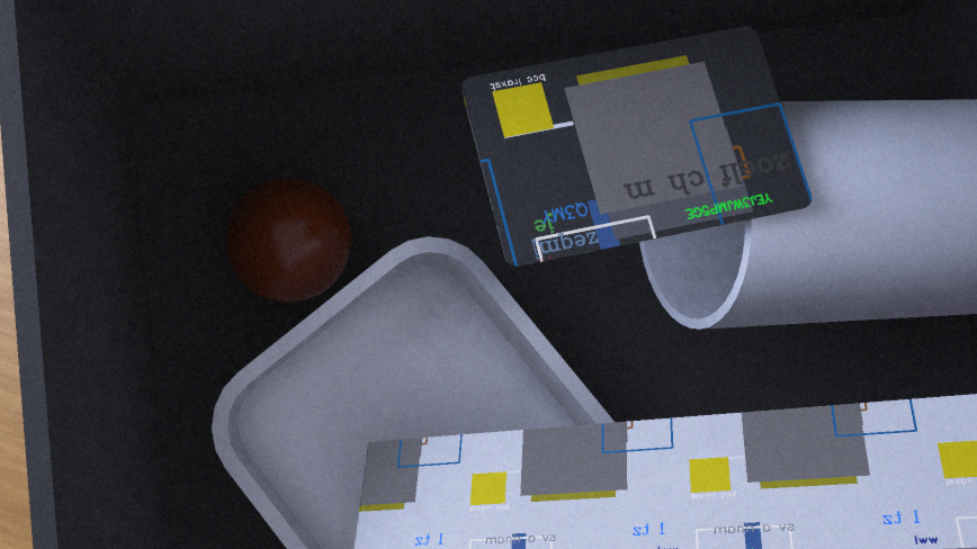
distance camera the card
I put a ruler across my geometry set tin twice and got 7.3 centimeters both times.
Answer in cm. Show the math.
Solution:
Physical size ≈ 5.4 cm
Edges: (617, 50), (655, 237)
Apparent size = √((655 - 617)² + (237 - 50)²) = 191 px
Focal length ≈ 1220 px
Depth = focal length × physical size / apparent size = 1220 × 5.4 / 191 = 34.5 cm
